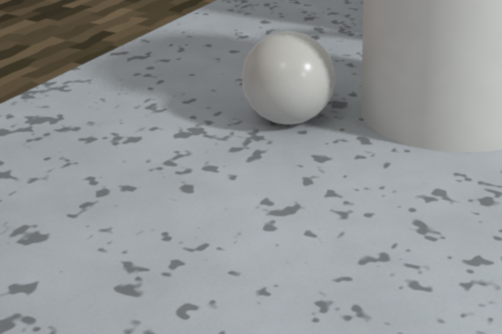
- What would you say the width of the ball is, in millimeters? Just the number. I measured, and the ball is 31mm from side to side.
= 31
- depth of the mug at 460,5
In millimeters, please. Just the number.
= 270
